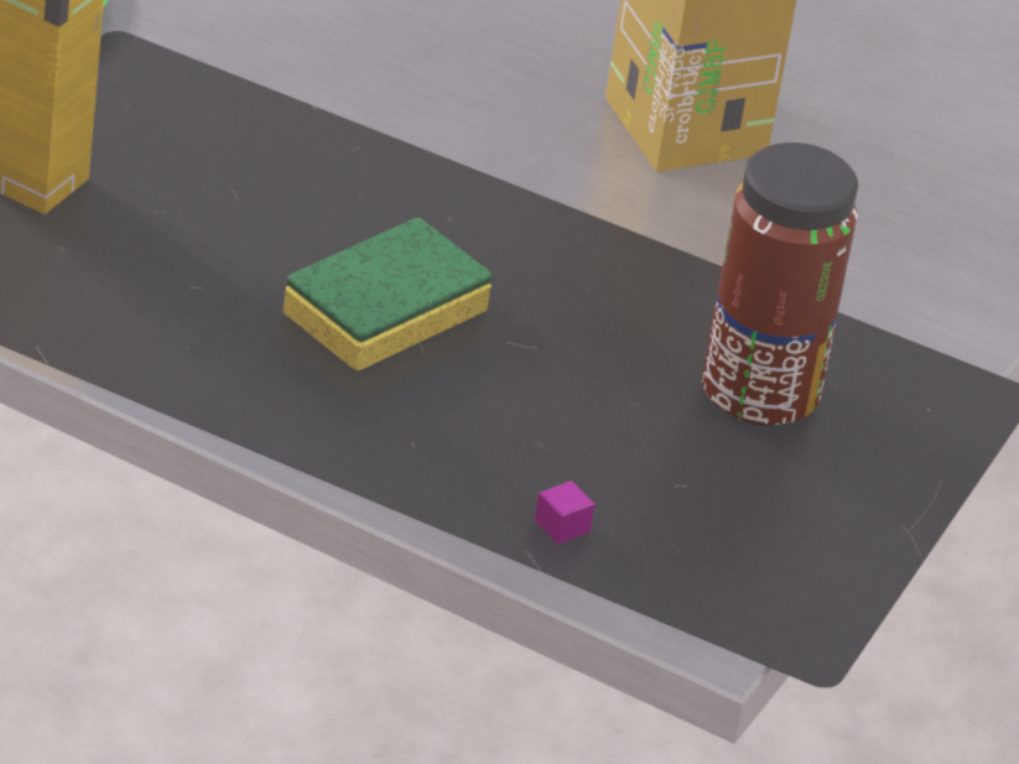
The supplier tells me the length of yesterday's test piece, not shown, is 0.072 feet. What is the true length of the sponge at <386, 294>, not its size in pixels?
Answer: 0.3 feet
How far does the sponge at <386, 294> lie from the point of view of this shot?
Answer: 8 feet
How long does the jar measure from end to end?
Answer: 0.5 feet
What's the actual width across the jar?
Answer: 0.2 feet
